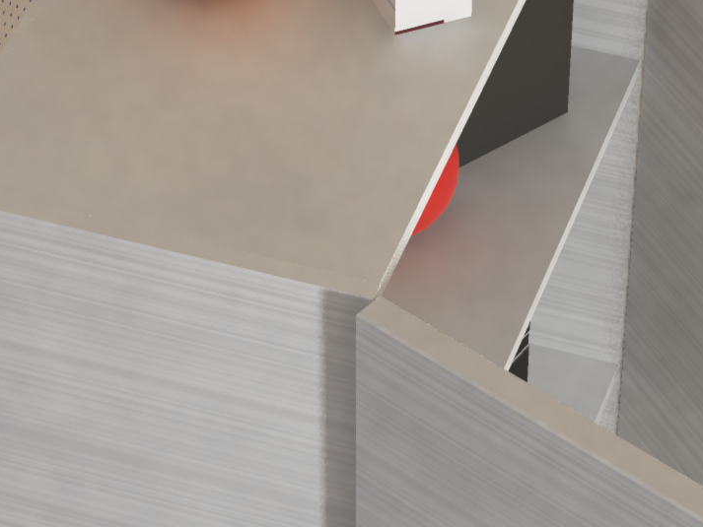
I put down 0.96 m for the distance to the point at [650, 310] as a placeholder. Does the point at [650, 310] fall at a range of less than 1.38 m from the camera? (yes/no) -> no
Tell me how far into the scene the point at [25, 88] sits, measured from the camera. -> About 1.4 m.
